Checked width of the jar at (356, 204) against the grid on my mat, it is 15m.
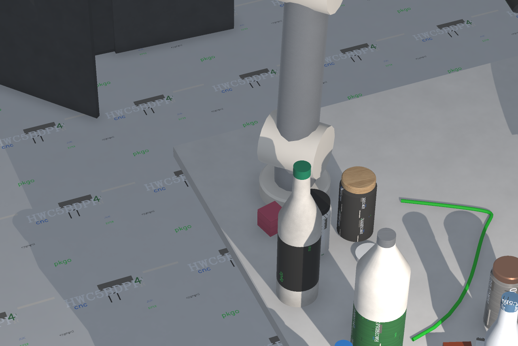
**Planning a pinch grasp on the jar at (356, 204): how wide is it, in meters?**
It looks closer to 0.07m, so I'd double-check that 15m.

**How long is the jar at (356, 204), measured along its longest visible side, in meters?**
0.15m

